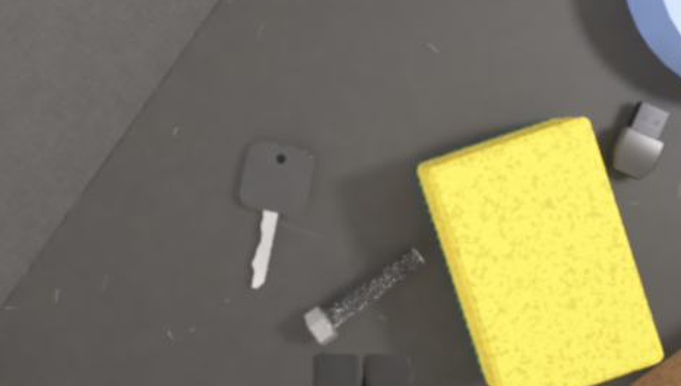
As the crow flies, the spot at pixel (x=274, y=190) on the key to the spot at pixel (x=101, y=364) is 10 cm.
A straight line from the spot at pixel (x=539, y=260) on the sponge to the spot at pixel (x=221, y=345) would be 13 cm long.
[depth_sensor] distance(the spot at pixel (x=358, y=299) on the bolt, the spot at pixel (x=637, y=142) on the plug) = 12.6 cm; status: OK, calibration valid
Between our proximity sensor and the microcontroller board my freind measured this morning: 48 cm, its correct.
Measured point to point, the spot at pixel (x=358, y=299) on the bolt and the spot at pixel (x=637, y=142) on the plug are 12.6 cm apart.
